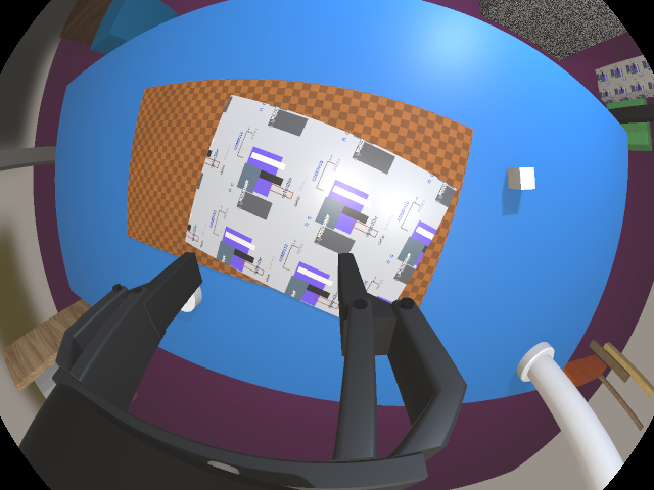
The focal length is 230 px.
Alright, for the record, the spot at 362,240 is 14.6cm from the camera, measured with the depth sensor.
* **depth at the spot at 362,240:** 14.6cm
